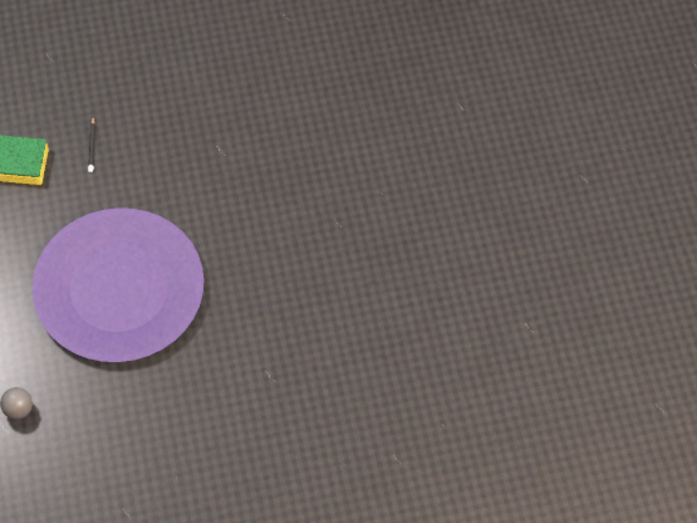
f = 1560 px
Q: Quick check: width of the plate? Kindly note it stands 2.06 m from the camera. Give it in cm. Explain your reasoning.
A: Distance from the camera ≈ 206.0 cm, as given
Edges: (33, 284), (202, 284)
Size in the image = 202 - 33 = 169 px
Physical size = distance from the camera · size in the image / focal length = 206.0 · 169 / 1560 = 22.3 cm
